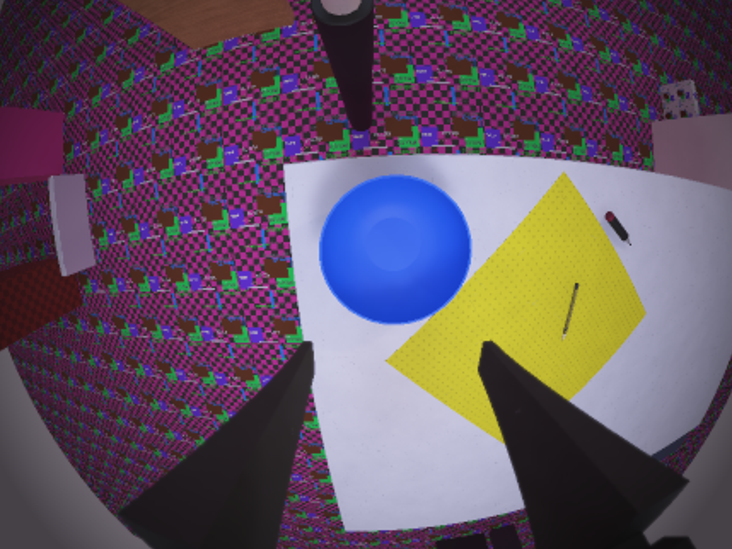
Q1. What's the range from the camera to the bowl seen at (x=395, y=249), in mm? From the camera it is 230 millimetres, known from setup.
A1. 230

